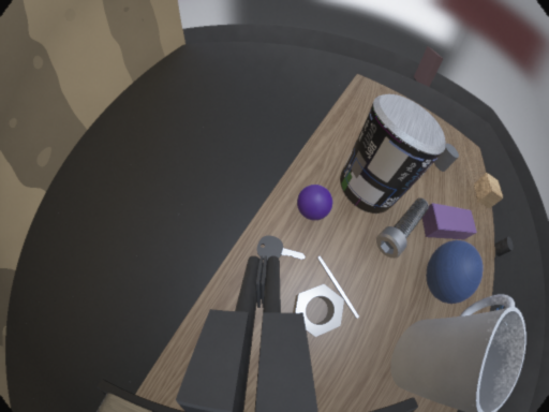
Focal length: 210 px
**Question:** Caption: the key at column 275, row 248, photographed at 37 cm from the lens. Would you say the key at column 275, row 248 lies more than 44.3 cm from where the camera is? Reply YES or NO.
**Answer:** NO

